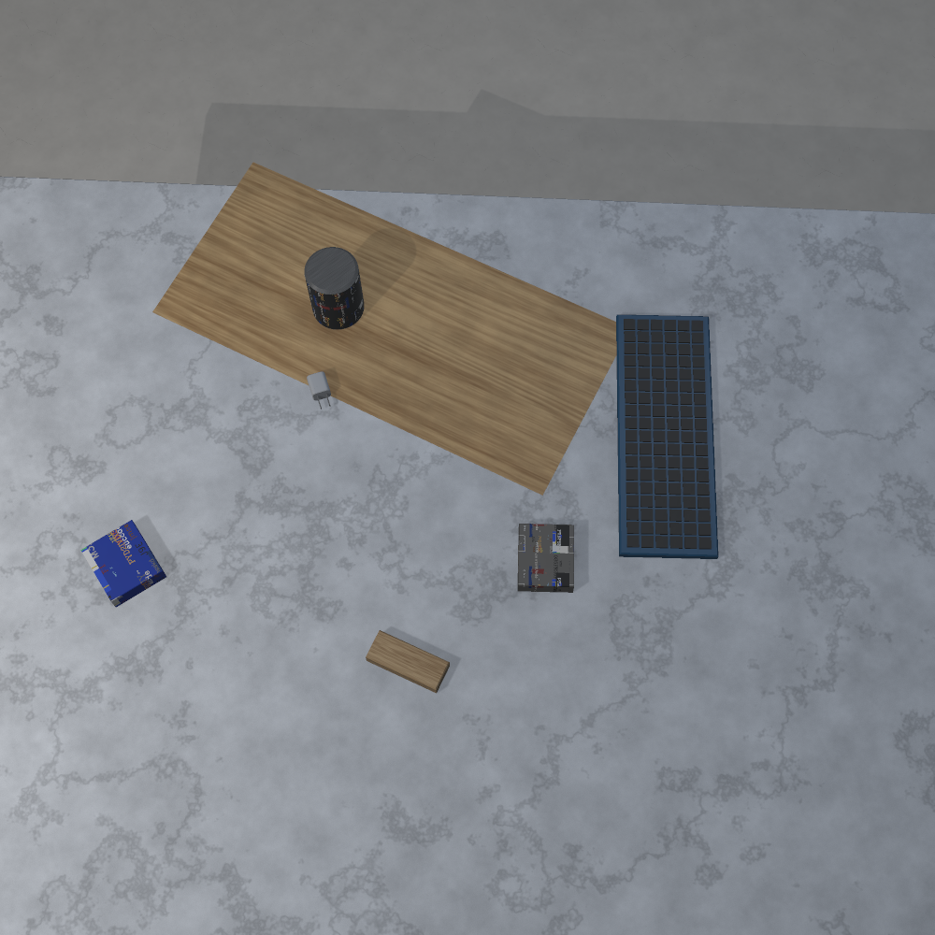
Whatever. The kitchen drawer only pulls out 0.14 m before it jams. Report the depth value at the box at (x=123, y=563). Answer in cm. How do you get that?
Physical size ≈ 7.5 cm
Endpoints: (98, 578), (148, 548)
Size in the image = √((148 - 98)² + (578 - 548)²) = 58 px
Focal length ≈ 1420 px
Distance from the camera = focal length × physical size / size in the image = 1420 × 7.5 / 58 = 183.6 cm
